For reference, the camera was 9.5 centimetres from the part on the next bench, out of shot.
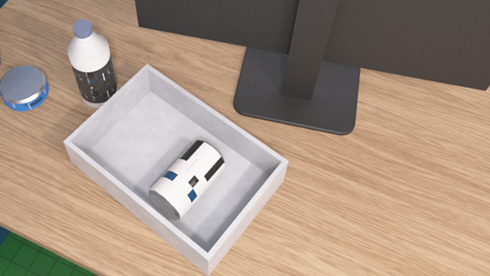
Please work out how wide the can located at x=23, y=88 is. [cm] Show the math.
Depth ≈ 102.6 cm
Edge pixels: (2, 98), (45, 77)
Size in pixels = √((45 − 2)² + (98 − 77)²) = 48 px
Focal length ≈ 570 px
Actual size = depth × size in pixels / focal length = 102.6 × 48 / 570 = 8.6 cm
